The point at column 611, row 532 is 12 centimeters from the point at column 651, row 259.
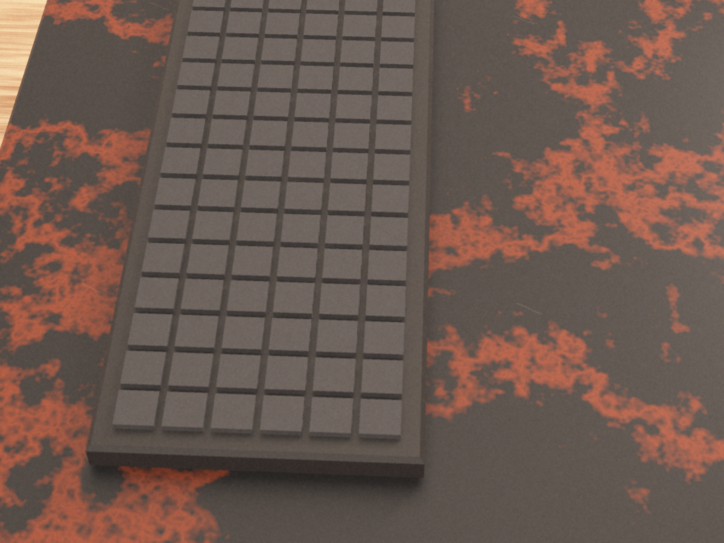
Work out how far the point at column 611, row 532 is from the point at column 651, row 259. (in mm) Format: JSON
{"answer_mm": 120}
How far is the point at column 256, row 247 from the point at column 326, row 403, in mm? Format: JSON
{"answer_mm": 75}
